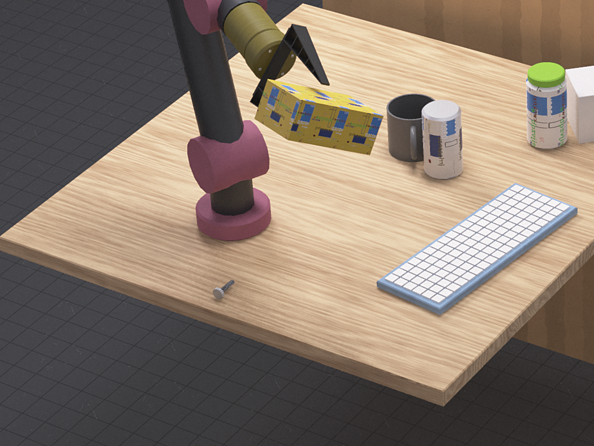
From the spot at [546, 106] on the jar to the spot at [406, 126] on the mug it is 0.24 m.
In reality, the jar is 0.07 m wide.
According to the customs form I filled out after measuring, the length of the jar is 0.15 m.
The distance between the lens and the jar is 4.58 m.
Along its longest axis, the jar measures 0.15 m.
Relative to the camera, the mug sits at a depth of 4.59 m.
